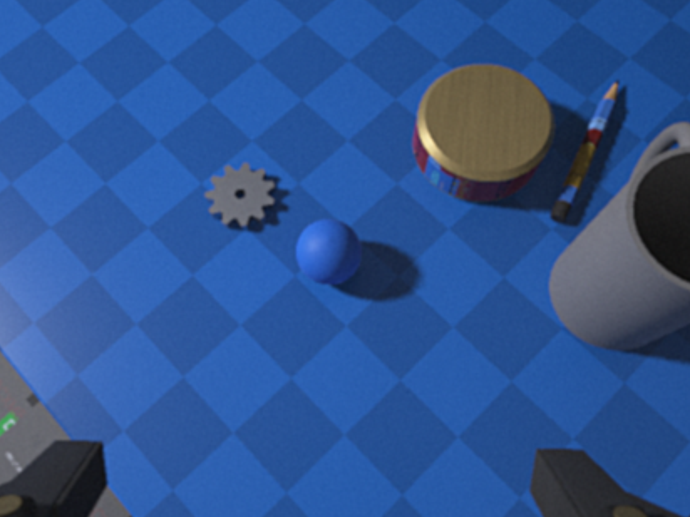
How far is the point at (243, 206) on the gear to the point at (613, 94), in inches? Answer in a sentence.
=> That's roughly 10.2 inches.
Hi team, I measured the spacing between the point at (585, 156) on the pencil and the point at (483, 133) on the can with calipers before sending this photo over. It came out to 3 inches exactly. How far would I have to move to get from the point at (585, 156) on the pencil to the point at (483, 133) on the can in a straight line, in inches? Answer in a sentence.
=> I get 3 inches.
